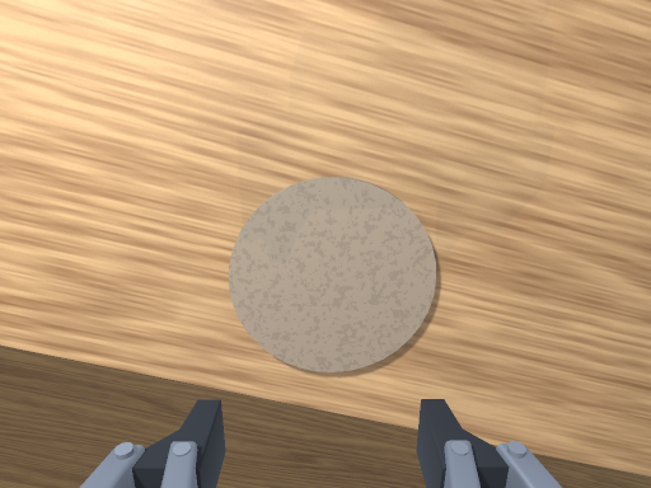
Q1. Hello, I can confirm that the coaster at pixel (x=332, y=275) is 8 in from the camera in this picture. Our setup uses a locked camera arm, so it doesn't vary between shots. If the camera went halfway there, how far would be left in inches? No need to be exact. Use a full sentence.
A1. That comes to 4 in.

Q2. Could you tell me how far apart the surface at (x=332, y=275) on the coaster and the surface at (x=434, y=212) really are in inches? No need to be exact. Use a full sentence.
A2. From the surface at (x=332, y=275) on the coaster to the surface at (x=434, y=212) it is 2 in.

